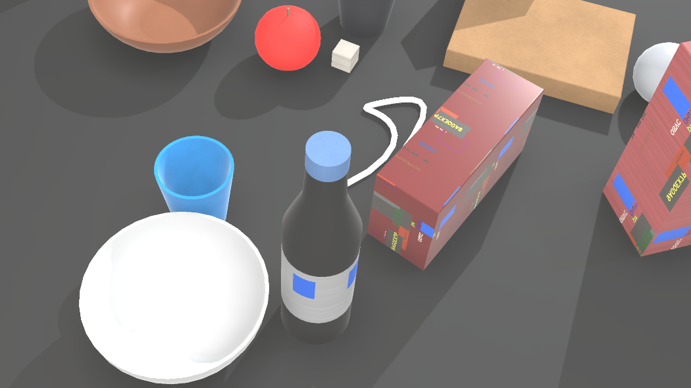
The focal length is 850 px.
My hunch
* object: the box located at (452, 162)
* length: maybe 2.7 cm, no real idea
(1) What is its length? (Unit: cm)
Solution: Roughly 20.1 cm
